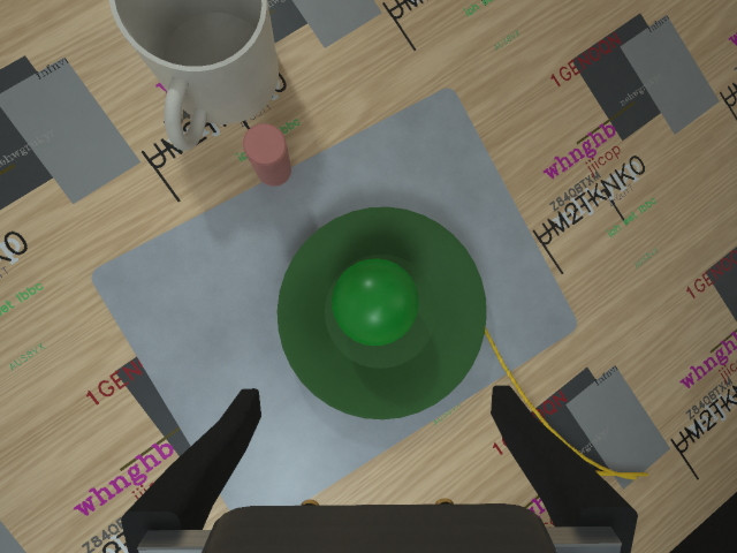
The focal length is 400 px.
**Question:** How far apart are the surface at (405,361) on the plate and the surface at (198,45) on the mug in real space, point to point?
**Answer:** 0.301 meters

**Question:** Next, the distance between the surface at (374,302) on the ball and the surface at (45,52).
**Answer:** 0.315 meters

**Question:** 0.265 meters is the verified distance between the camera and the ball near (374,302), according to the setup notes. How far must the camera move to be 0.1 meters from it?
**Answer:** 0.165 meters

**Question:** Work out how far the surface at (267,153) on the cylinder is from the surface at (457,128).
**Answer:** 0.17 meters

